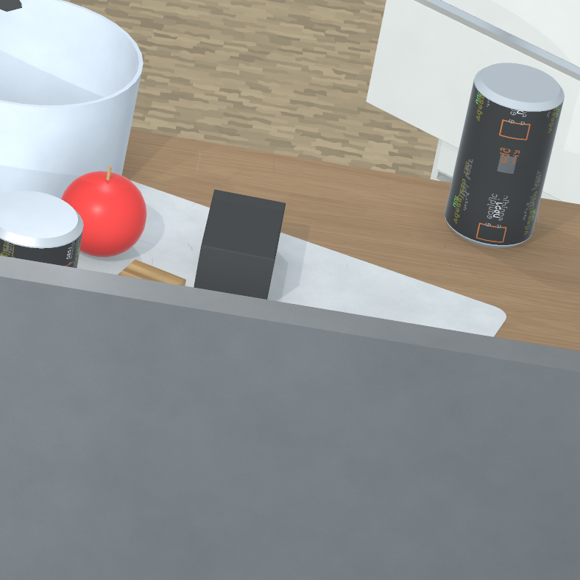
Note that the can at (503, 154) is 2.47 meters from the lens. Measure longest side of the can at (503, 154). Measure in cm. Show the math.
Depth = 247.0 cm (given)
Edges: (482, 245), (524, 65)
Size in the image = √((524 - 482)² + (245 - 65)²) = 185 px
Focal length ≈ 3410 px
Real size = depth · size in the image / focal length = 247.0 · 185 / 3410 = 13.4 cm
